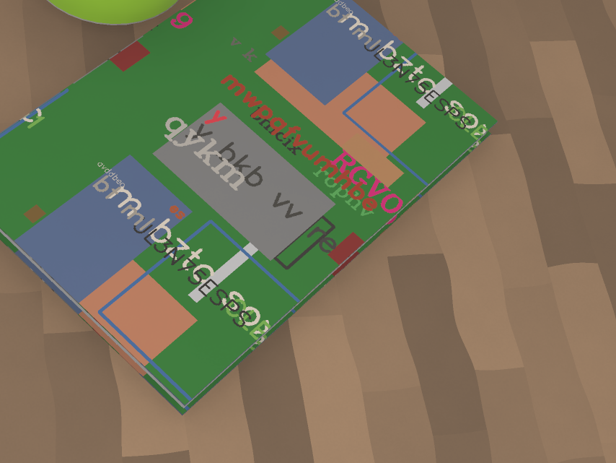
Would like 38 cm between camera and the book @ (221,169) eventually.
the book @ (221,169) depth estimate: 48 cm
